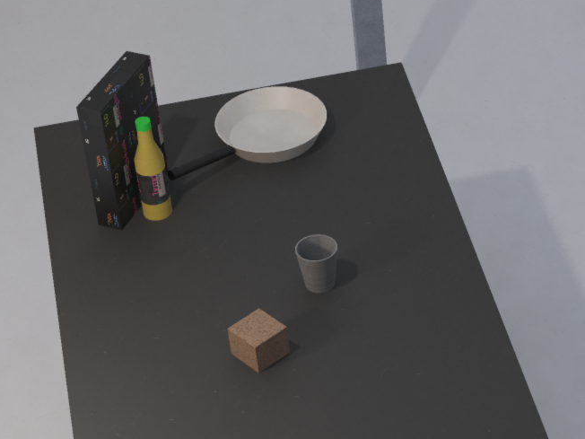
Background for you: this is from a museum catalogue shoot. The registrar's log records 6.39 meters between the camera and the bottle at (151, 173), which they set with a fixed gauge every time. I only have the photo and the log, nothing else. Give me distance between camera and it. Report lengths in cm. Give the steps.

Depth ≈ 639.0 cm, as given
Answer: 639.0 cm
